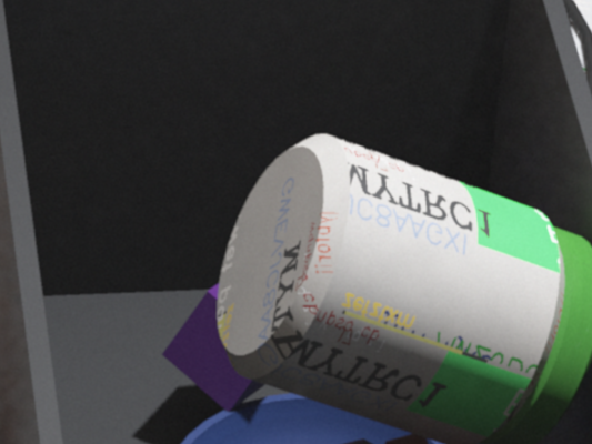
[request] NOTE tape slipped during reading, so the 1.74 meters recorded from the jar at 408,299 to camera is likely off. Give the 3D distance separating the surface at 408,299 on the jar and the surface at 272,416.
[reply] approx 0.19 meters
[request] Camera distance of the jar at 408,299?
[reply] I'd estimate 1.35 meters.
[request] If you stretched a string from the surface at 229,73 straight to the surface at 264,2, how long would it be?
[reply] About 0.03 meters apart.
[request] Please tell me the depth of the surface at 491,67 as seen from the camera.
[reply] Around 1.57 meters.
